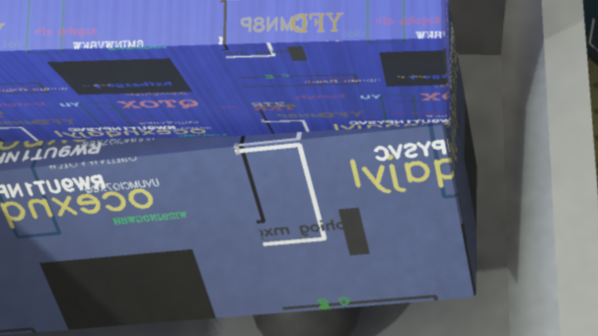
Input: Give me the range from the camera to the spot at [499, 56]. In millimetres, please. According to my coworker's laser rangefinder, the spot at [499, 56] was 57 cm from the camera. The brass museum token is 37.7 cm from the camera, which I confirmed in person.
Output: 570
